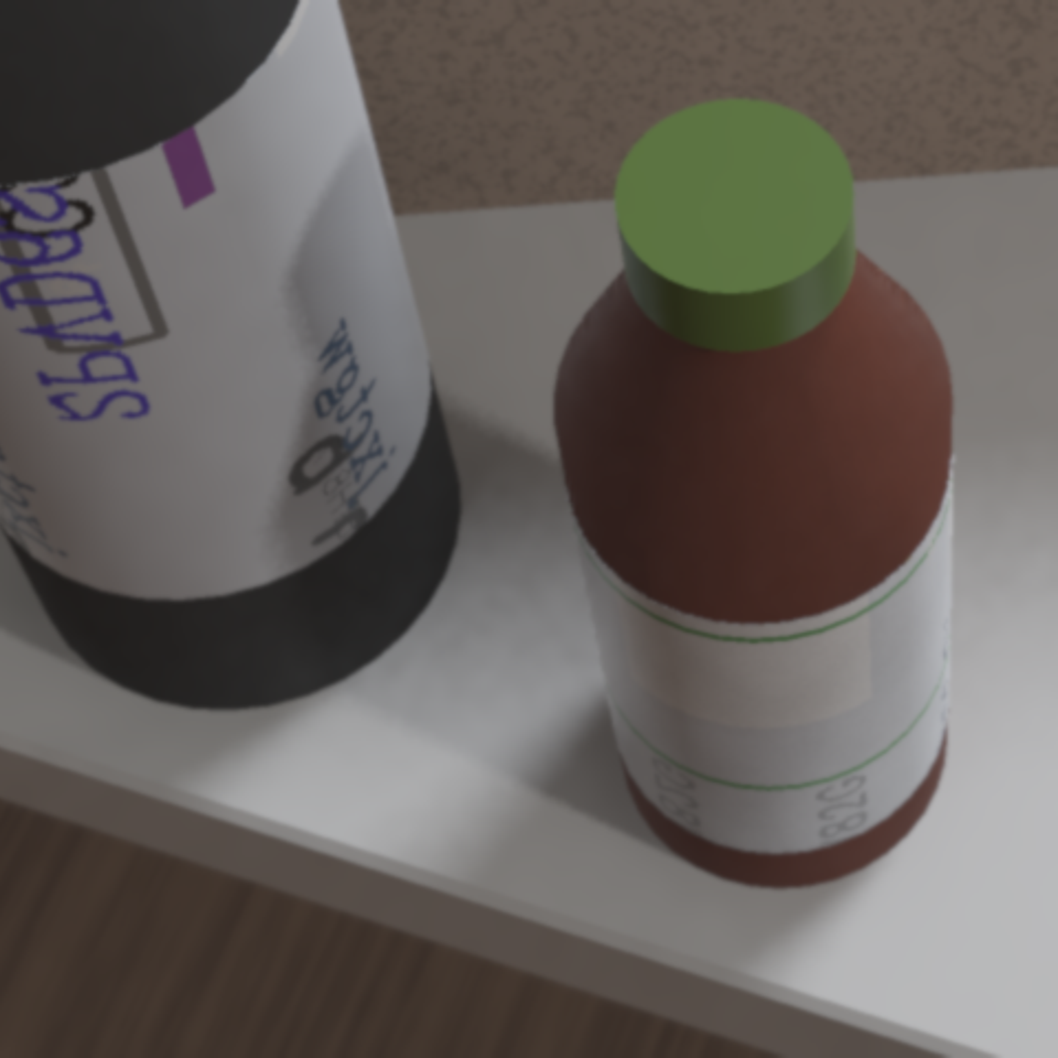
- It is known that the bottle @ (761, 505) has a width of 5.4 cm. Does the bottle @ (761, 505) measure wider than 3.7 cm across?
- yes
